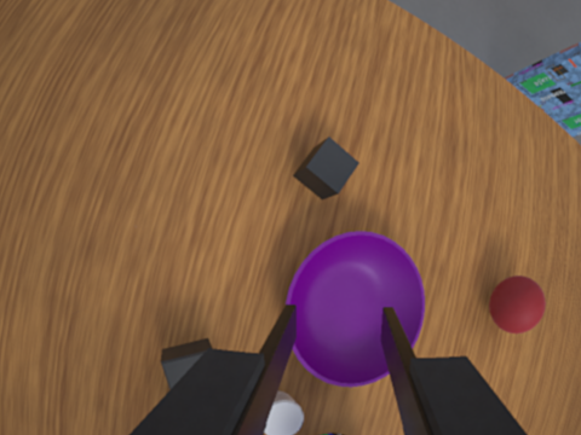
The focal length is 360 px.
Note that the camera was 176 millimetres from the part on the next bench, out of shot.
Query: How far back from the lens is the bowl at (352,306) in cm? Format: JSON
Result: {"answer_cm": 30.6}
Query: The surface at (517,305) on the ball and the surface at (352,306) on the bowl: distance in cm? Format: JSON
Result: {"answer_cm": 17.8}
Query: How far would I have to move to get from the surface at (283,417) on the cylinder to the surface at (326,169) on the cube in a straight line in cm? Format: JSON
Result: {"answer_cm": 20}
